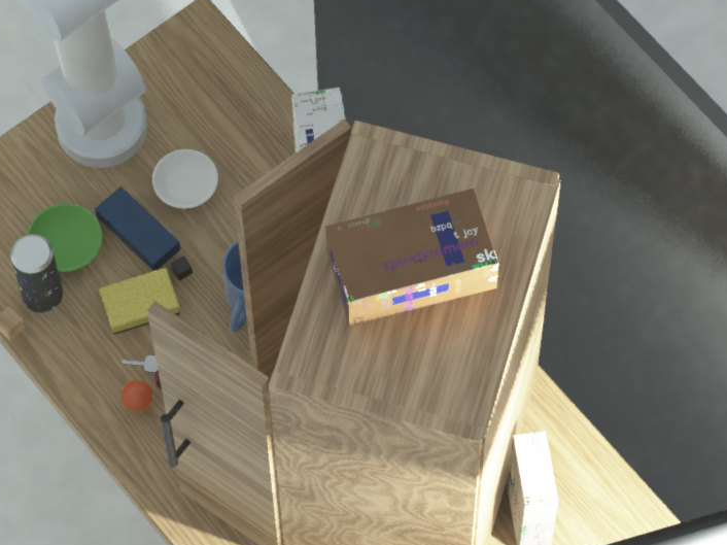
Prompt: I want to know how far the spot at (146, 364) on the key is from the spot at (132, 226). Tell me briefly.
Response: Looks like 0.19 meters.

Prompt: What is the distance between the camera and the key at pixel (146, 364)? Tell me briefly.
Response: Close to 3.81 meters.

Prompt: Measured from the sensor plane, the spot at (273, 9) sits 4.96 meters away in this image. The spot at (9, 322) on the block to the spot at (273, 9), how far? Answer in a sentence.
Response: I get 1.29 meters.

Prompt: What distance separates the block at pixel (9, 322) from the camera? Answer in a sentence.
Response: The camera is 3.81 meters from the block at pixel (9, 322).

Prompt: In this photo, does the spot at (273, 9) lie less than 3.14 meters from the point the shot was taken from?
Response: no

